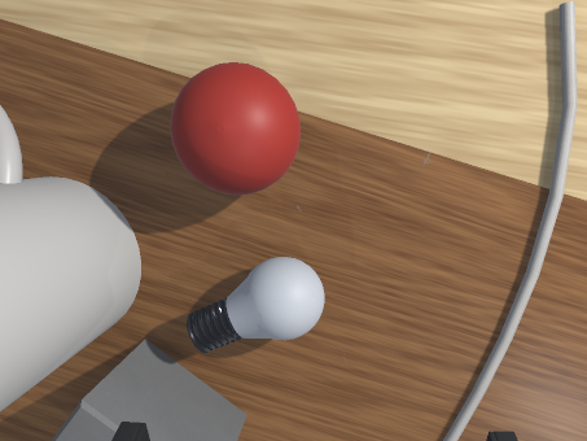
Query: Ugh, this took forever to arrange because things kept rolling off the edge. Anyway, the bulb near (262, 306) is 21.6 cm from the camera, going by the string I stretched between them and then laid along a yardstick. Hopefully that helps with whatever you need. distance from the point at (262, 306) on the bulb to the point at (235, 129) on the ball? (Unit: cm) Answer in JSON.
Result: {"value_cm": 7.7}
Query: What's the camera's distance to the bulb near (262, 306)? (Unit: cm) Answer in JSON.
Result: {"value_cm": 21.6}
